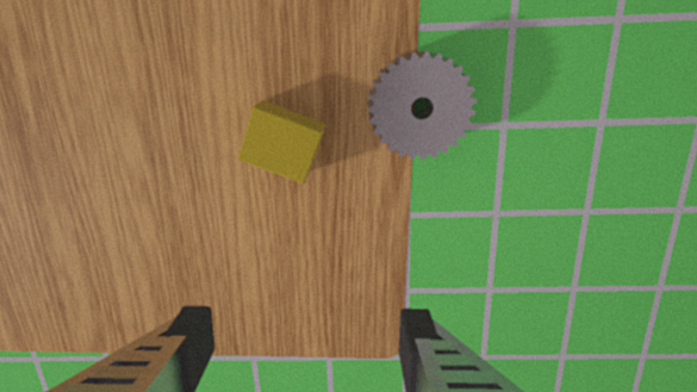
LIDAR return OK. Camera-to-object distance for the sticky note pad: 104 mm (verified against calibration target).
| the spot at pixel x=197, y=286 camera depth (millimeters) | 245 |
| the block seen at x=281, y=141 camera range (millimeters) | 193 |
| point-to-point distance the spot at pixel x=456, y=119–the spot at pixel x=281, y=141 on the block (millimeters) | 79 |
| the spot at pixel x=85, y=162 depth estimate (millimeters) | 221 |
